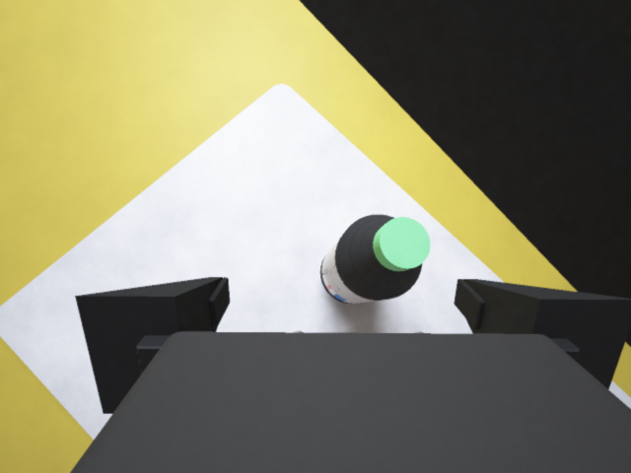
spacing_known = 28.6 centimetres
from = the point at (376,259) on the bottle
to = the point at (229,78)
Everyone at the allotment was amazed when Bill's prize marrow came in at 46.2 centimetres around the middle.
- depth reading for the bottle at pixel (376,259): 19.8 centimetres.
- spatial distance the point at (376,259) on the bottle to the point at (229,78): 28.6 centimetres.
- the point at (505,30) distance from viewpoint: 48.7 centimetres.
